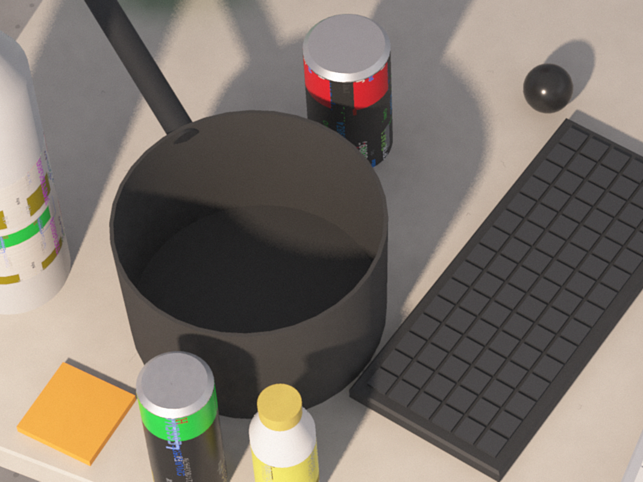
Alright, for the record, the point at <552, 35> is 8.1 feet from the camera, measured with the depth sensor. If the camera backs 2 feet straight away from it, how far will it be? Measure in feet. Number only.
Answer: 10.1
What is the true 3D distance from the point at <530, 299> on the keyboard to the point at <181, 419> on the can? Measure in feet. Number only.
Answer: 1.3
